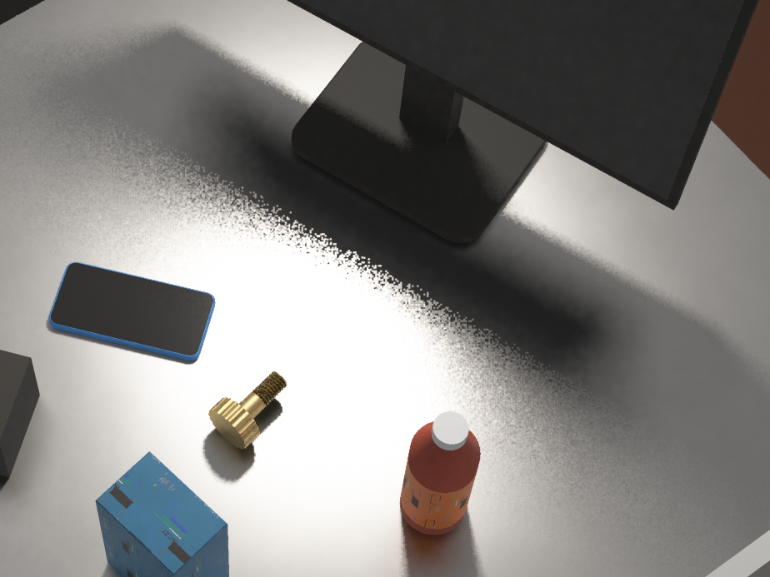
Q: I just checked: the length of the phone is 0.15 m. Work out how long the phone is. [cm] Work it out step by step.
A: Physical size = 15.0 cm (your figure)
Answer: 15.0 cm
